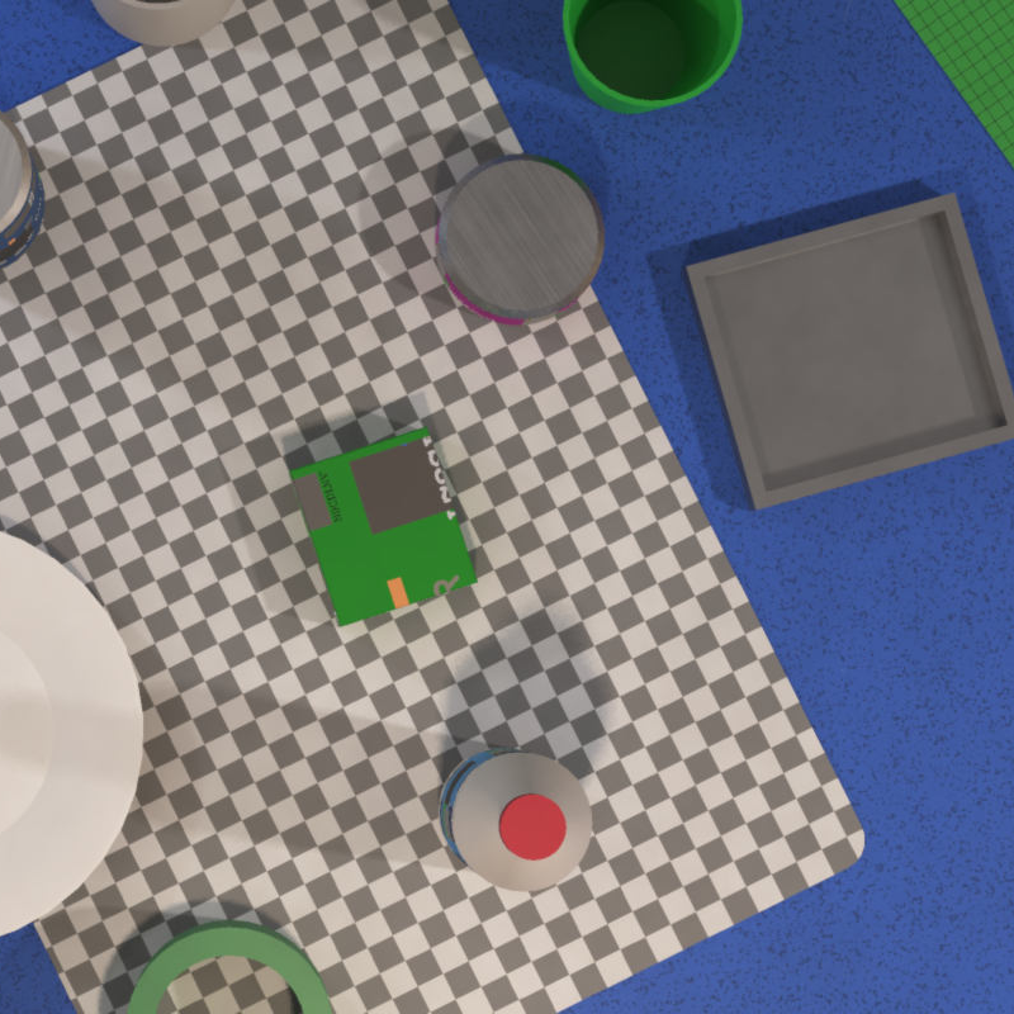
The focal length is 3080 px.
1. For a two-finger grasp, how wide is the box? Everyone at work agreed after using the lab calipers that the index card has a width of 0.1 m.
0.07 m
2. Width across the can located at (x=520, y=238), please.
0.09 m
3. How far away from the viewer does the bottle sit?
1.41 m
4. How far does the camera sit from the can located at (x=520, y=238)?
1.57 m
